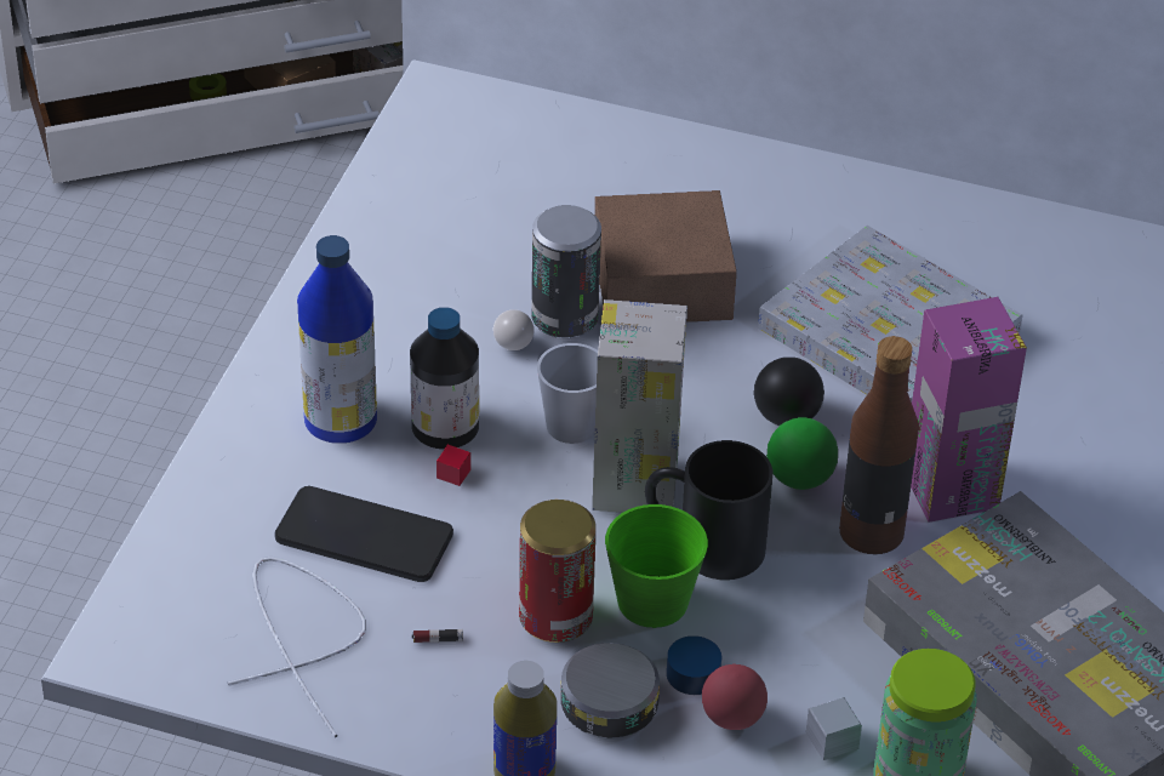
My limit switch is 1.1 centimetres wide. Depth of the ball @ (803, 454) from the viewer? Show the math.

Actual span ≈ 6.4 cm
Opposite edges: (771, 465), (836, 441)
Span in the image = √((836 - 771)² + (465 - 441)²) = 69 px
Focal length ≈ 3060 px
Depth = focal length · actual span / span in the image = 3060 · 6.4 / 69 = 283.8 cm
